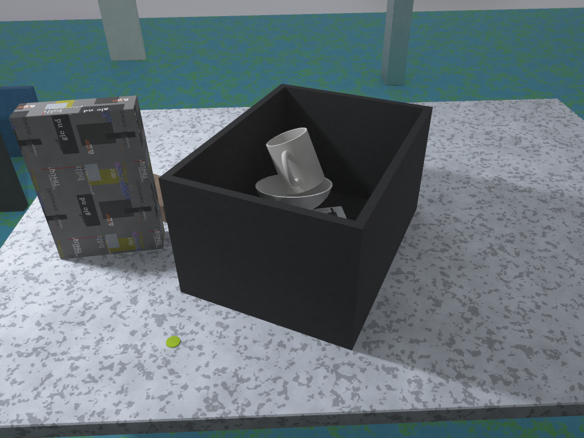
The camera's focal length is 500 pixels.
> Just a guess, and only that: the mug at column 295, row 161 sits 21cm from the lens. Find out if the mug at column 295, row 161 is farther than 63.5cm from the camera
yes
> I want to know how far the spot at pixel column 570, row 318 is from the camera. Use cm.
76.8cm
